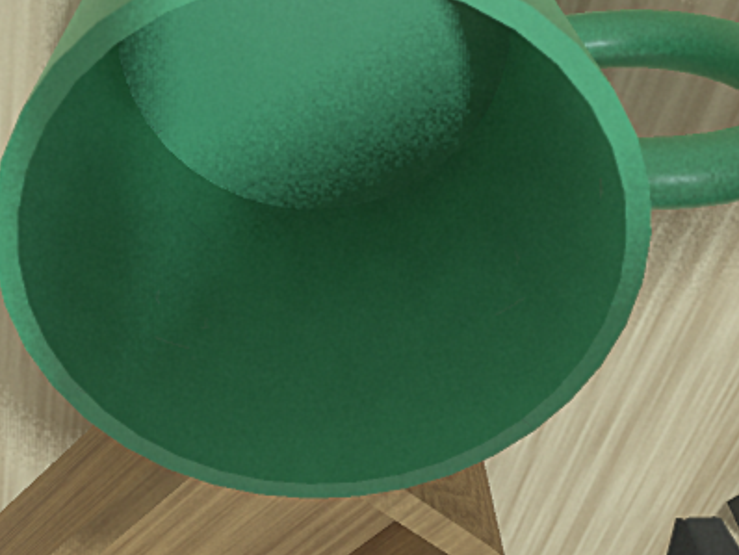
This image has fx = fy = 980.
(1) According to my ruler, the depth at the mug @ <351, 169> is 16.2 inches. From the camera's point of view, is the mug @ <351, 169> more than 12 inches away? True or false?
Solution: true
